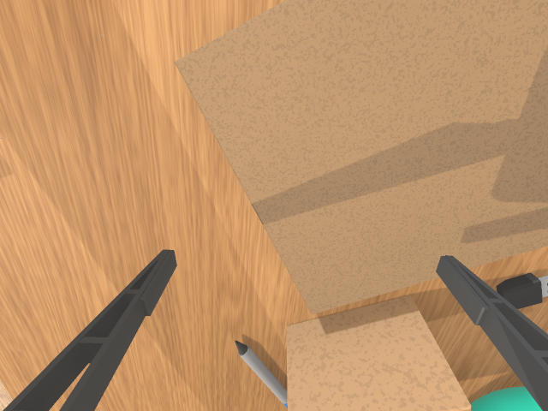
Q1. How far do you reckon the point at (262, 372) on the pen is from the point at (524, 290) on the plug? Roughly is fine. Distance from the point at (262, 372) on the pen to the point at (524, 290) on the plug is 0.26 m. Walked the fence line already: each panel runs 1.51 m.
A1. 0.26 m

